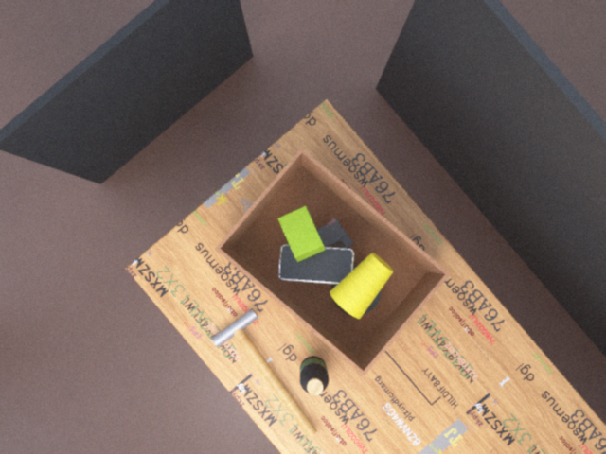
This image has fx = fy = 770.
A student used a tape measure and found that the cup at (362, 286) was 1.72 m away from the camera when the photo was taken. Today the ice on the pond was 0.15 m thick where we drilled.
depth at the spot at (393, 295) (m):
1.98
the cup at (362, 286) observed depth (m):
1.72
